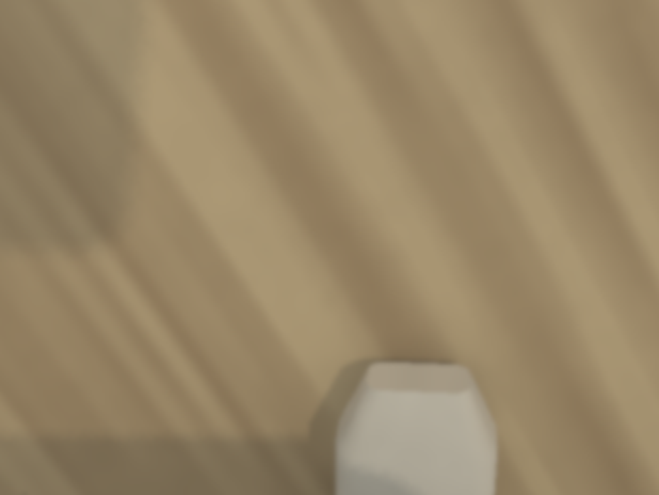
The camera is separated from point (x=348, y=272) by 9.2 cm.
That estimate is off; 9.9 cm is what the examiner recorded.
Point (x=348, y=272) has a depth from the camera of 9.9 cm.
